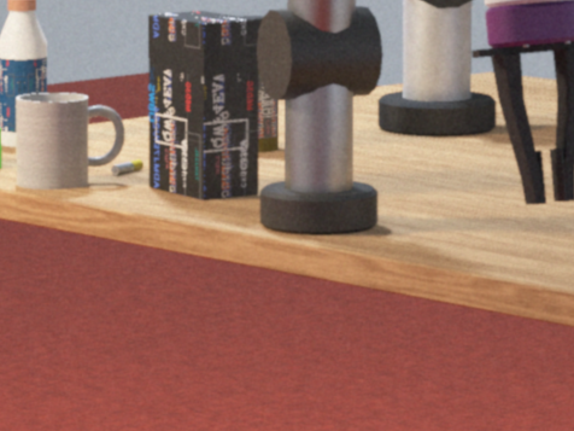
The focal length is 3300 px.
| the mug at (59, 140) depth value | 3.18 meters. |
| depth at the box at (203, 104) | 3.11 meters. |
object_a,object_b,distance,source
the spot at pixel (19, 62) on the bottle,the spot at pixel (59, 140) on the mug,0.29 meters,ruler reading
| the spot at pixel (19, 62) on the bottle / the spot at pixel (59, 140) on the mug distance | 0.29 meters. |
